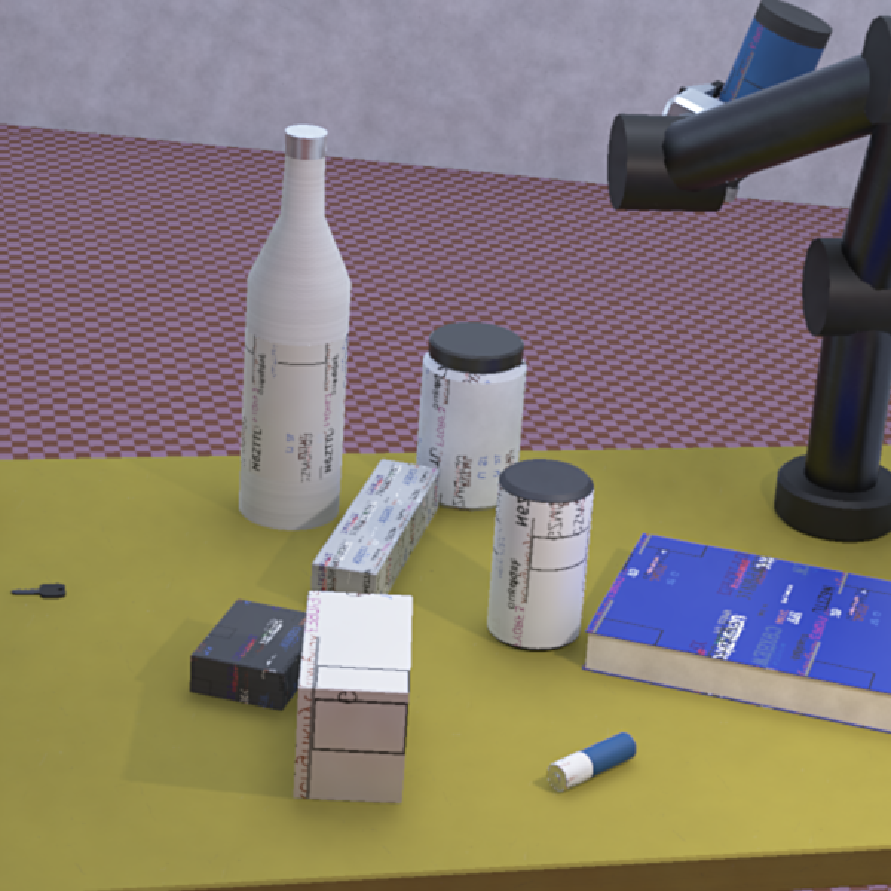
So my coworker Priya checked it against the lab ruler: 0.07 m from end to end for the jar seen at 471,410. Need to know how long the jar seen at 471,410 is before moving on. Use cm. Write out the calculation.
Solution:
True size ≈ 7.0 cm (given)
There's nothing to calculate: the length is 7.0 cm.
